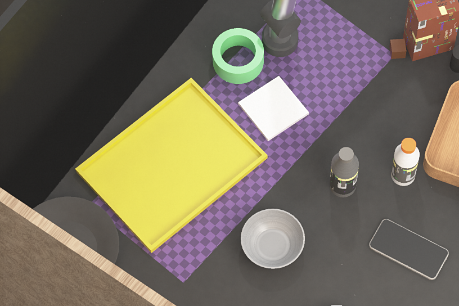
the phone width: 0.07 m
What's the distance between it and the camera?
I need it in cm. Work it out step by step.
Actual size = 7.0 cm (your figure)
Endpoints: (401, 264), (416, 234)
Size in pixels = √((416 − 401)² + (264 − 234)²) = 34 px
Focal length ≈ 1740 px
Distance = focal length × actual size ÷ size in pixels = 1740 × 7.0 ÷ 34 = 358.2 cm
